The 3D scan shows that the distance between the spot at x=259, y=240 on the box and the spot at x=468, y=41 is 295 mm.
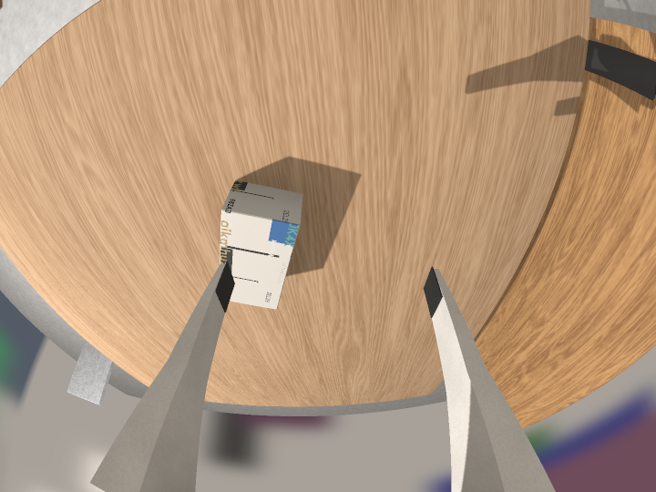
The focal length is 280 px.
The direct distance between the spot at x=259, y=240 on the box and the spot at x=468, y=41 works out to 295 mm.
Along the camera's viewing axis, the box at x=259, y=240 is 278 mm out.
